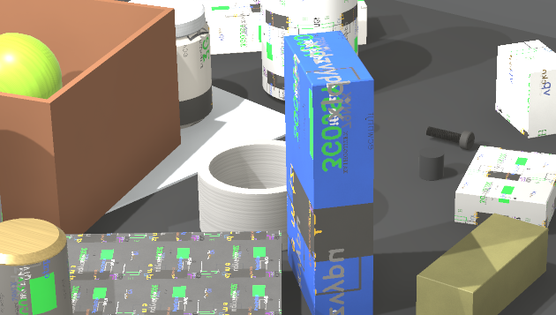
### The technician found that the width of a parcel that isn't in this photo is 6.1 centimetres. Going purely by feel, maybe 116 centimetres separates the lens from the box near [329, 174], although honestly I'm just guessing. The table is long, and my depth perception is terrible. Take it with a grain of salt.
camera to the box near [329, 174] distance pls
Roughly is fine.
about 111 centimetres

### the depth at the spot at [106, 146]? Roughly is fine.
about 129 centimetres

